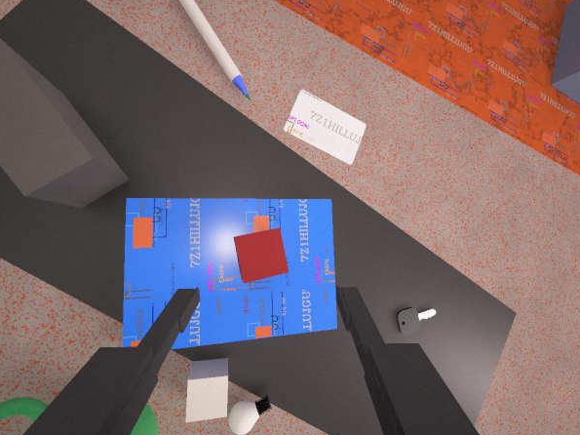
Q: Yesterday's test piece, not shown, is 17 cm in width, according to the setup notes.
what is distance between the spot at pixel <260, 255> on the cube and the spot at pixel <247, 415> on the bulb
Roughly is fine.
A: 14 cm
